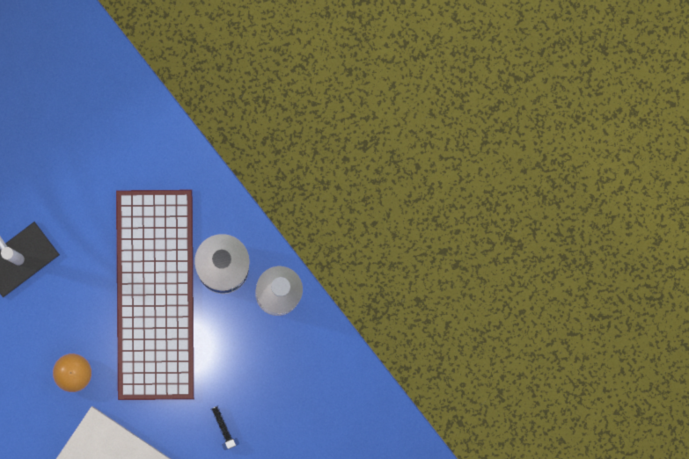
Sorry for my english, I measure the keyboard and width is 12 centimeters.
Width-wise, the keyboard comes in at 12 centimeters.
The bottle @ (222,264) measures 8 centimeters across.
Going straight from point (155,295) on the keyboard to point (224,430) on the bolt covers 24 centimeters.
